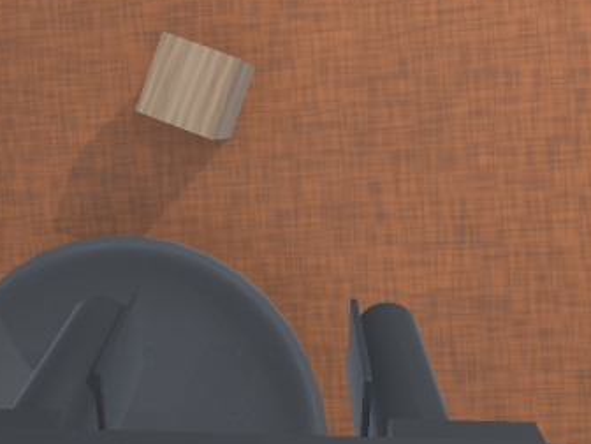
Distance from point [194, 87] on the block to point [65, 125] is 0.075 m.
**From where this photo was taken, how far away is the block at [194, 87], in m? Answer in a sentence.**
The camera is 0.206 m from the block at [194, 87].

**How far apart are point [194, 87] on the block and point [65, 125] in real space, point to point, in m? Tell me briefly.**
According to the information above, 0.075 m.

